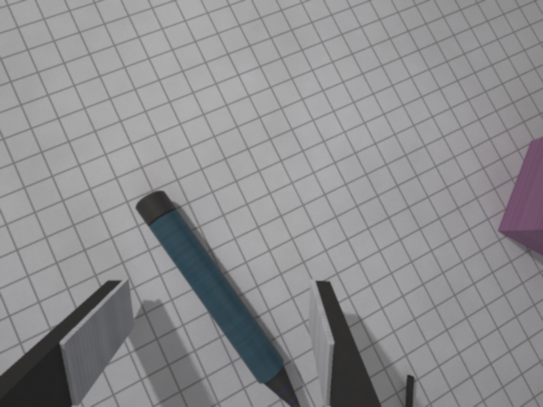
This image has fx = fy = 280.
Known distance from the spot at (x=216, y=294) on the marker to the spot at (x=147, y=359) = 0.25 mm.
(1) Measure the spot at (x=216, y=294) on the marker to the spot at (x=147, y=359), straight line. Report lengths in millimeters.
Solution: 0.25 mm can't be right. It looks like about 46 mm.
